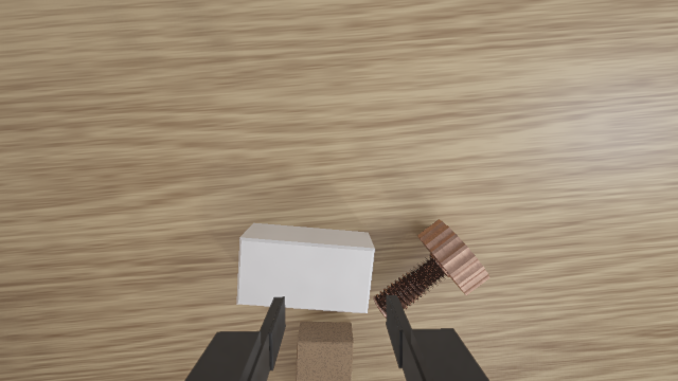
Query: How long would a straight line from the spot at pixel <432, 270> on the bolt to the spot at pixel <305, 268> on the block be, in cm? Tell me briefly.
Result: They're about 8.2 cm apart.
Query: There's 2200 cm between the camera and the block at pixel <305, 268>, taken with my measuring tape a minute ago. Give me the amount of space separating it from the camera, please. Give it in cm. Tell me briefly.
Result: About 19.3 cm, going by the photo. Is 2200 cm a typo?
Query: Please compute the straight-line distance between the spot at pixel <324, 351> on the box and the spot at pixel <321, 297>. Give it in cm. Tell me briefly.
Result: Roughly 4.7 cm in a straight line.
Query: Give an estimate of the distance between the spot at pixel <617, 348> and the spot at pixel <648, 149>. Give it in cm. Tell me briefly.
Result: It comes to 15.7 cm.
